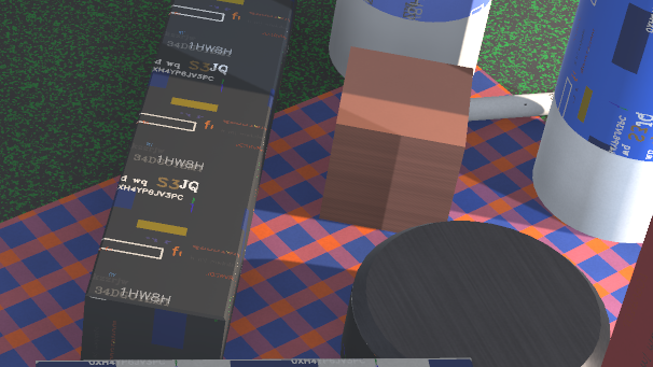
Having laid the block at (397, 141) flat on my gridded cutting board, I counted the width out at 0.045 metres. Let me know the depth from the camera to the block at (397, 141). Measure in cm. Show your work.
Actual size = 4.5 cm (as stated)
Edge pixels: (334, 132), (462, 155)
Size in the image = sqrt((462 - 334)**2 + (155 - 132)**2) = 130 px
Focal length ~ 1880 px
Depth = focal length * actual size / size in the image = 1880 * 4.5 / 130 = 65.1 cm
